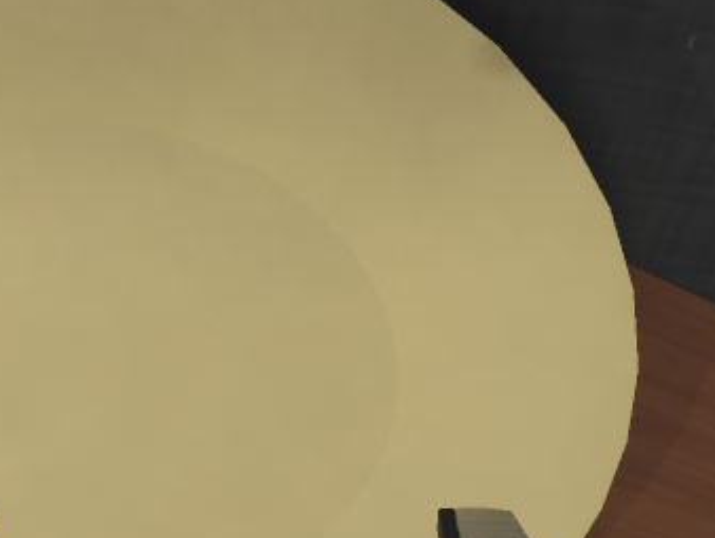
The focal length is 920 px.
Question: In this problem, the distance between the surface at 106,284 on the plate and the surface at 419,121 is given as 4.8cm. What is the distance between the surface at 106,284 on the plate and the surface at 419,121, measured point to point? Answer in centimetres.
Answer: 4.8cm

